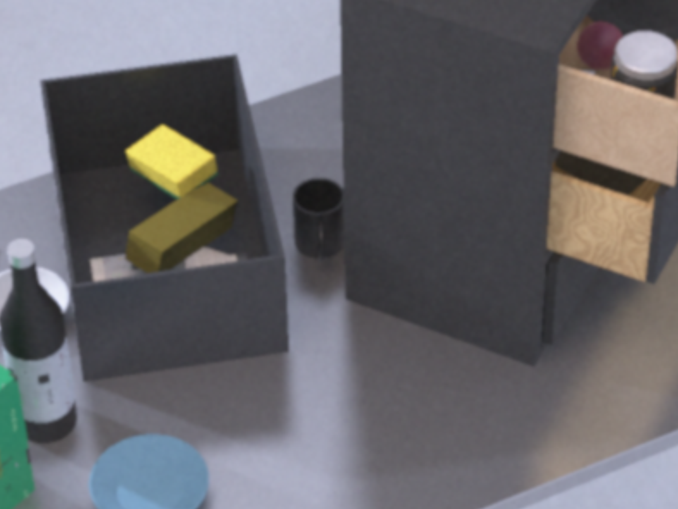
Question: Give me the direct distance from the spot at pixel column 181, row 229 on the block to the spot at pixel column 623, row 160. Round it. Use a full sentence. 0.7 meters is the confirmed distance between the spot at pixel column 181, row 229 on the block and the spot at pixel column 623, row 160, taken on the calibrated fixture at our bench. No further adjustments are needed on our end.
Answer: Measured point to point, the spot at pixel column 181, row 229 on the block and the spot at pixel column 623, row 160 are 0.7 meters apart.

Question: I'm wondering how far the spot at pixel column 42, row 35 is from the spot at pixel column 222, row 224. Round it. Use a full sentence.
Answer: Going straight from the spot at pixel column 222, row 224 to the spot at pixel column 42, row 35 covers 2.1 meters.

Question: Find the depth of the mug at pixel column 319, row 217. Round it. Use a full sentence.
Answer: The mug at pixel column 319, row 217 has a depth from the camera of 3.7 meters.

